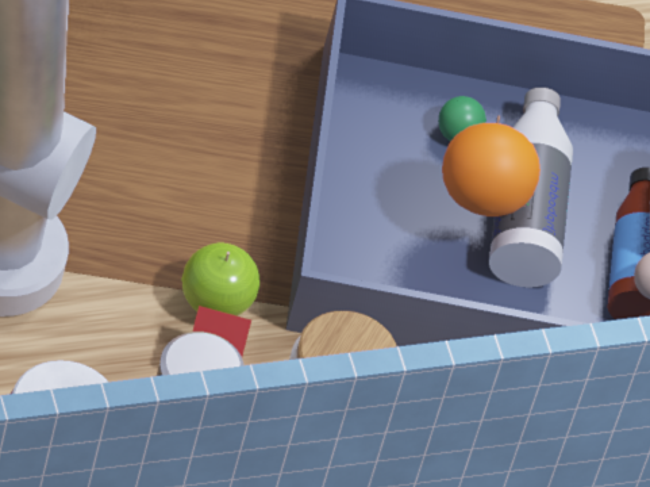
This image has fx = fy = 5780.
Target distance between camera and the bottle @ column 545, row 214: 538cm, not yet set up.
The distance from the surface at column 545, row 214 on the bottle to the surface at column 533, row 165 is 5cm.
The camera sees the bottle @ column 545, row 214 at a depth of 469cm.
